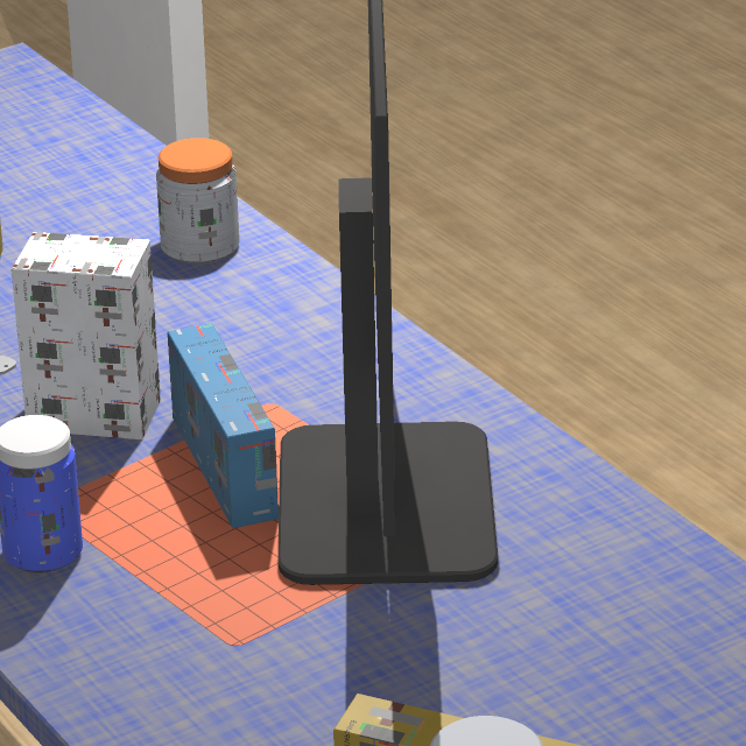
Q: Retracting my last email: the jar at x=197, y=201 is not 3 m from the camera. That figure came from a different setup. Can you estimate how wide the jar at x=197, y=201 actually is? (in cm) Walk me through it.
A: Distance from the camera ~ 264.4 cm
Edge pixels: (158, 203), (236, 198)
Span in the image = sqrt((236 - 158)**2 + (203 - 198)**2) = 78 px
Focal length ~ 2890 px
Physical span = distance from the camera * span in the image / focal length = 264.4 * 78 / 2890 = 7.1 cm
